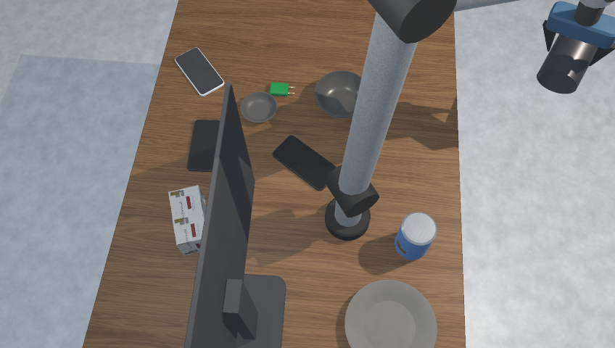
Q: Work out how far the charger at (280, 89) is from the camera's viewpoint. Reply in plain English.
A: Measured from the camera, the charger at (280, 89) is 134.8 centimetres away.
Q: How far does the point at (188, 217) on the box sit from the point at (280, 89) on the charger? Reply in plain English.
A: In the real scene, the point at (280, 89) on the charger and the point at (188, 217) on the box are separated by 42.7 centimetres, point to point.
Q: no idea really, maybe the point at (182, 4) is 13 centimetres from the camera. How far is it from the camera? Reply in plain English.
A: The range from the camera to the point at (182, 4) is 150.6 centimetres.
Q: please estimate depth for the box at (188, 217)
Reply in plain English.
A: Relative to the camera, the box at (188, 217) sits at a depth of 113 centimetres.
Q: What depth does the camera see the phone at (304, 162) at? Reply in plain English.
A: The distance between the lens and the phone at (304, 162) is 126.3 centimetres.
